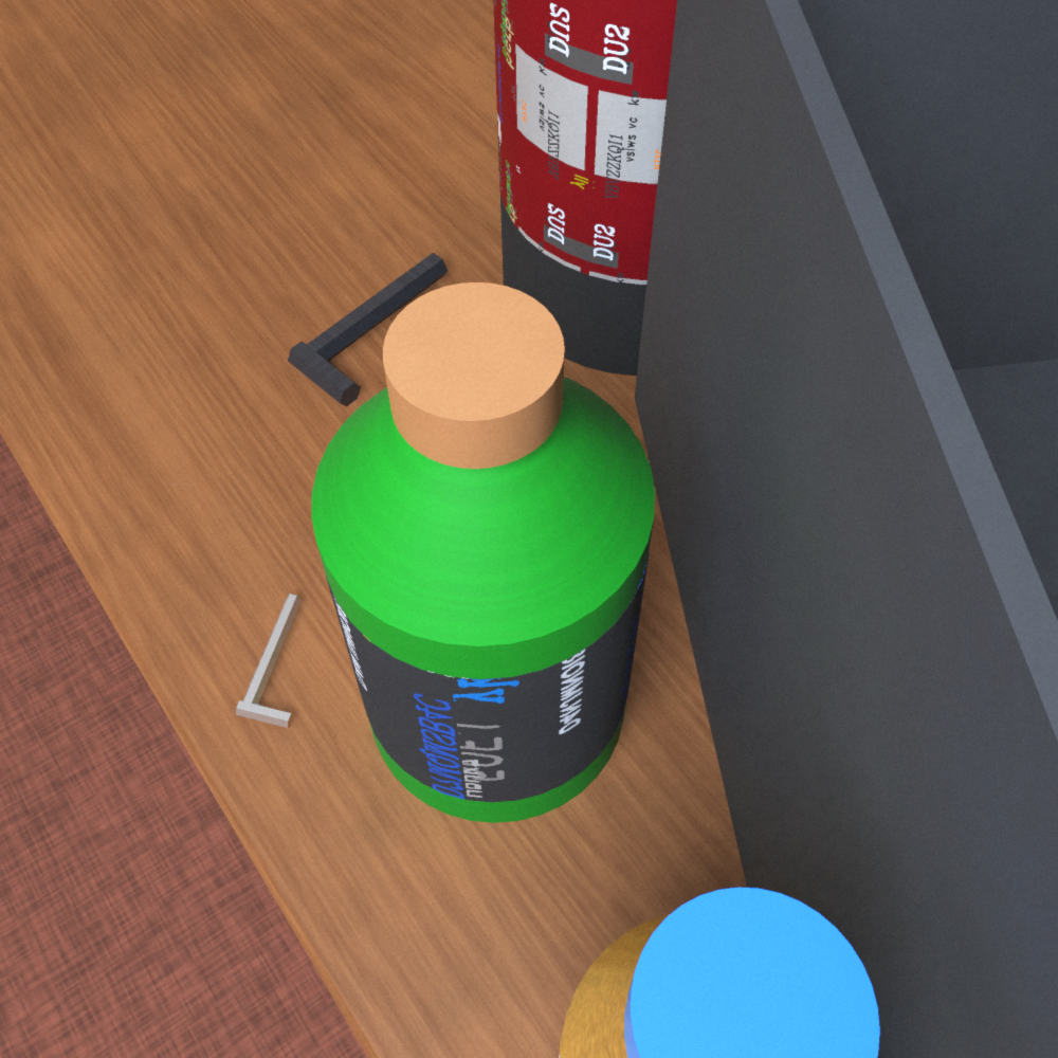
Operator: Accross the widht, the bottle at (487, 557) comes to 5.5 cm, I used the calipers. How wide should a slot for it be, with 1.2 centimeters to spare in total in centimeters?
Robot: 6.7 centimeters.
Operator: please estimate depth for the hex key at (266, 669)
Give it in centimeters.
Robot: 27 centimeters.
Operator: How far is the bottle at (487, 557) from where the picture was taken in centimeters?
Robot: 17.9 centimeters.
